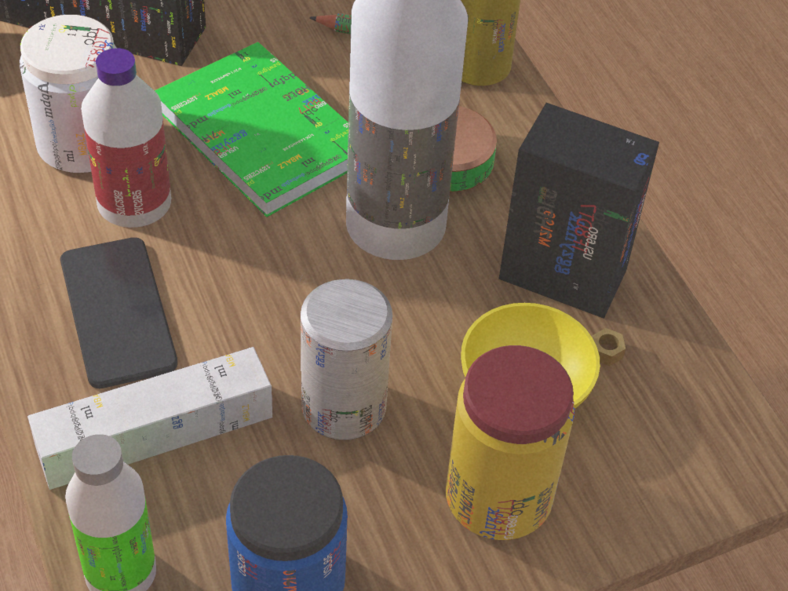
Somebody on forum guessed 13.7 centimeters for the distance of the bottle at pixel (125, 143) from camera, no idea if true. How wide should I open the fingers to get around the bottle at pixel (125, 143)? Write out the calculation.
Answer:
Depth ≈ 115.7 cm
Edges: (87, 143), (163, 131)
Apparent size = √((163 - 87)² + (143 - 131)²) = 77 px
Focal length ≈ 1430 px
Real size = depth · apparent size / focal length = 115.7 · 77 / 1430 = 6.2 cm
